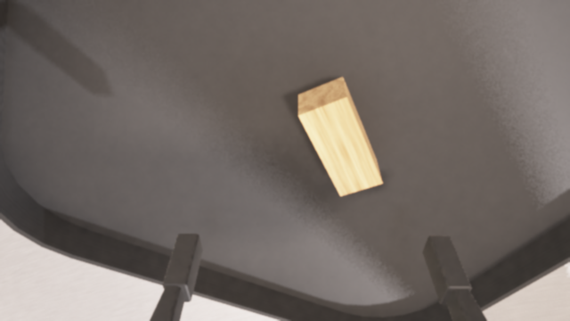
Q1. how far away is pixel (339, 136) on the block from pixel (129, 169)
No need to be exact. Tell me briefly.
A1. About 11 cm apart.

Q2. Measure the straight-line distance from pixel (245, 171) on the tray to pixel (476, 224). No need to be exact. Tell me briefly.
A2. Roughly 13 cm.

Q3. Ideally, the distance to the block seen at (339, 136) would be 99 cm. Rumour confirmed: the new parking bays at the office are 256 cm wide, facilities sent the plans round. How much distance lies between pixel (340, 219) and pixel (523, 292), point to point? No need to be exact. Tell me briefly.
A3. Close to 15 cm.

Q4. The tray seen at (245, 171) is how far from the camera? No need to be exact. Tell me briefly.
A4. Roughly 18 cm.

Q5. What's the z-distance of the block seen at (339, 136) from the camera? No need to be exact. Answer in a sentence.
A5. I'd say 15 cm.

